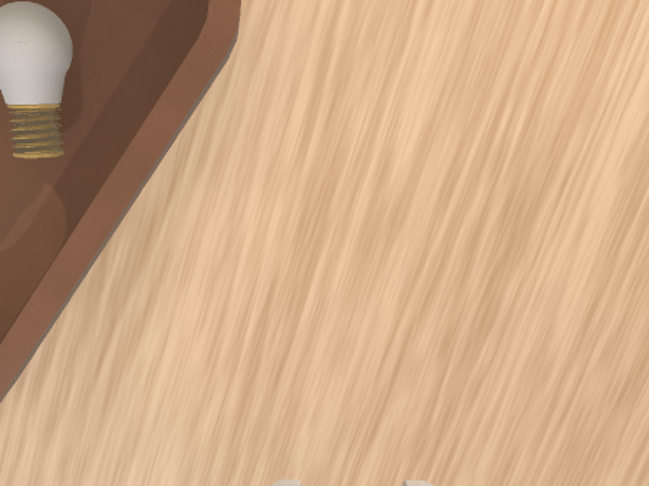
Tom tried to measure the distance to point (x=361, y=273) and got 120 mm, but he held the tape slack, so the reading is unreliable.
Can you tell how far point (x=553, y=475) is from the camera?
255 mm.
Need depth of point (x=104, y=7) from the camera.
201 mm.
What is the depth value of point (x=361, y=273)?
230 mm.
